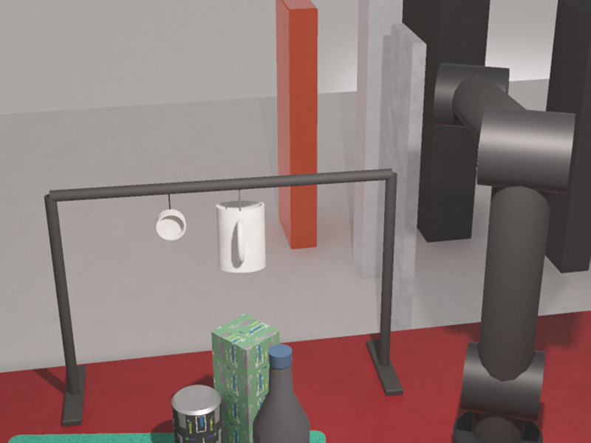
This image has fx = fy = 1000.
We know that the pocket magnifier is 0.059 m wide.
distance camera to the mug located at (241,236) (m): 1.6
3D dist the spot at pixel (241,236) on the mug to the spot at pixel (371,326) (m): 2.1
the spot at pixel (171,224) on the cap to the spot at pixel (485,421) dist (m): 0.6
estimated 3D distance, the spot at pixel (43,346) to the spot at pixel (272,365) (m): 2.4
